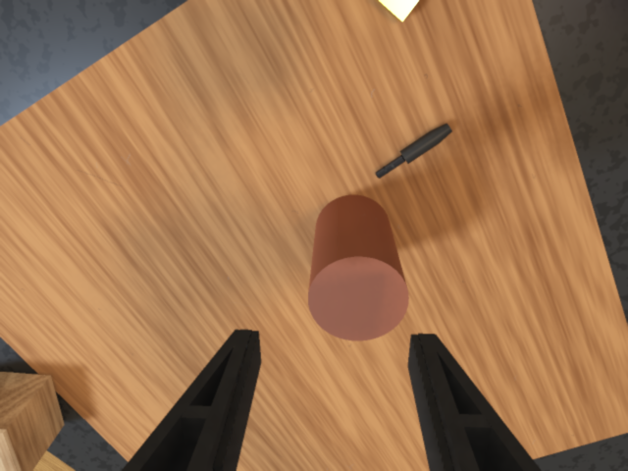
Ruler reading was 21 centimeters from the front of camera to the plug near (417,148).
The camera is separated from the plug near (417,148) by 21 centimeters.
